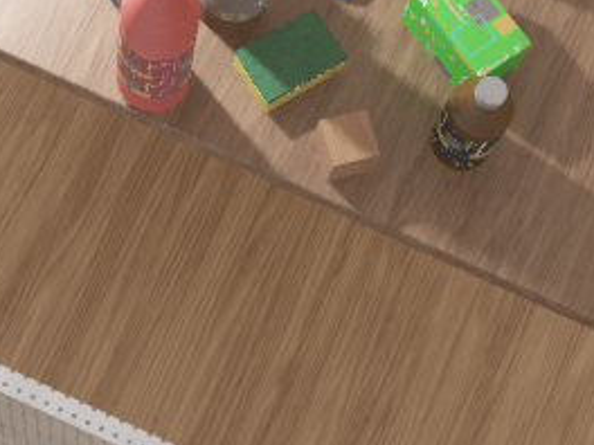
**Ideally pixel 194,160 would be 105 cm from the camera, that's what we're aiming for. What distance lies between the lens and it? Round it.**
272 cm

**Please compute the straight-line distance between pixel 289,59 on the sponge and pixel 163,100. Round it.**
14 cm

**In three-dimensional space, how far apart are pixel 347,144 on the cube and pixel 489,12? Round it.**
20 cm

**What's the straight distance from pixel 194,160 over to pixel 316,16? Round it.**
75 cm

